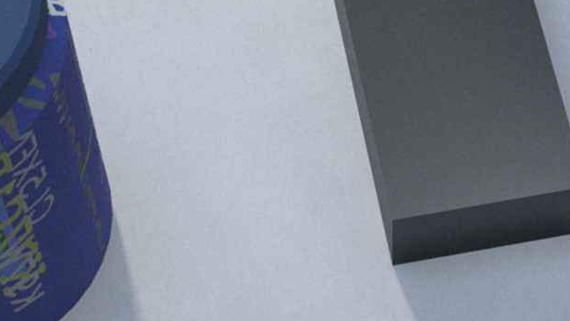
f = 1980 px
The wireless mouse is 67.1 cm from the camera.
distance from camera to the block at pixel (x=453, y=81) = 57.1 cm
